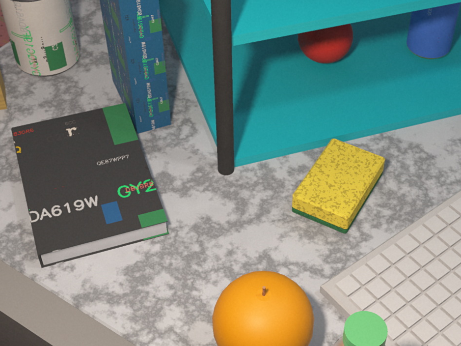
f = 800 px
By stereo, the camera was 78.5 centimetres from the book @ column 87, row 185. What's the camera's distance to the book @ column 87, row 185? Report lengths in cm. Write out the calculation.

Distance ≈ 78.5 cm (from the question)
There's nothing to calculate: the depth is 78.5 cm.
